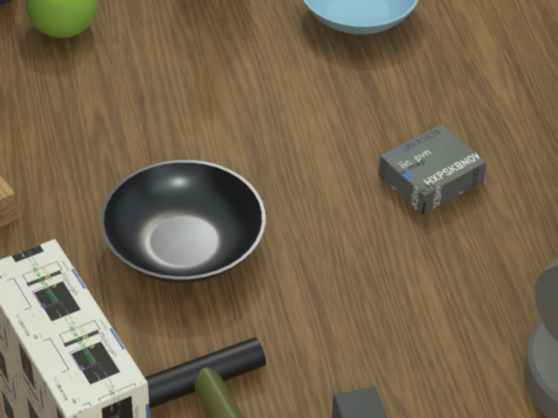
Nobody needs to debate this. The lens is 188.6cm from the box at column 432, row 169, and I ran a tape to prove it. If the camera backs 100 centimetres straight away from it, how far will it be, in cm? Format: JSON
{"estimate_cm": 288.6}
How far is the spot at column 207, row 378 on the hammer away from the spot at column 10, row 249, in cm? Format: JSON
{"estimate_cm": 31.3}
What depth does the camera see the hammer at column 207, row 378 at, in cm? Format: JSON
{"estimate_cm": 166.6}
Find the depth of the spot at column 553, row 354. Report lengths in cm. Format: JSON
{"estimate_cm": 168.3}
